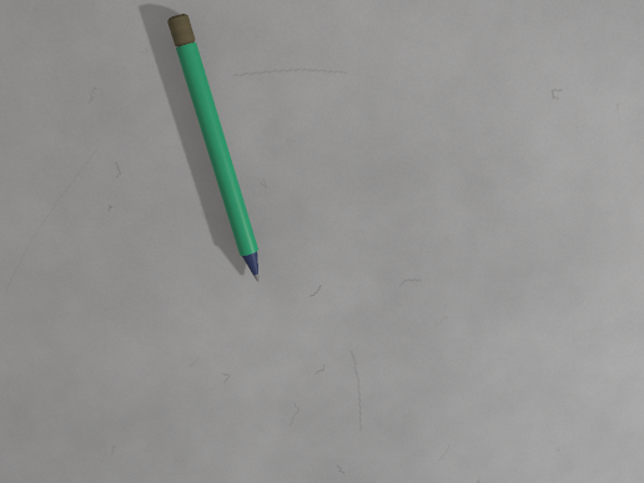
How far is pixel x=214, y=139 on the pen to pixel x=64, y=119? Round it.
0.06 m
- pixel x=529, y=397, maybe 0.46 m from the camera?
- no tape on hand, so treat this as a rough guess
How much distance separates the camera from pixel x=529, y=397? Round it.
0.32 m
